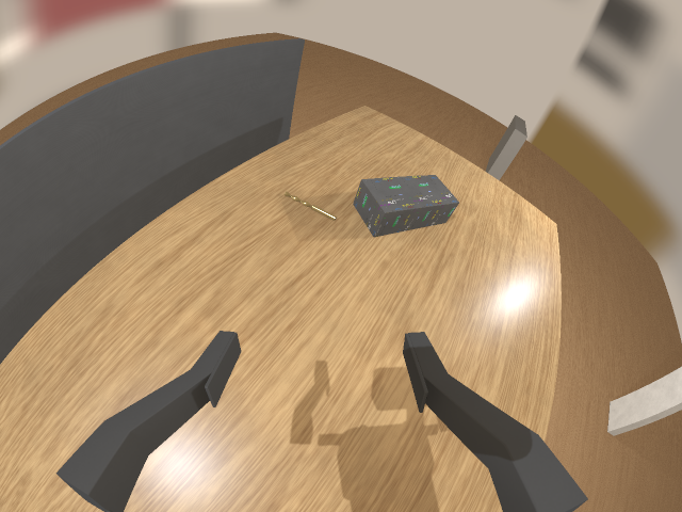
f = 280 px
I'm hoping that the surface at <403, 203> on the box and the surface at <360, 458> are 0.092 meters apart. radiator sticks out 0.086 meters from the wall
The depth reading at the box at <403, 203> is 0.377 meters.
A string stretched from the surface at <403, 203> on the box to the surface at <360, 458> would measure 0.314 meters.
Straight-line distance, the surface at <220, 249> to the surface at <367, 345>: 0.208 meters.
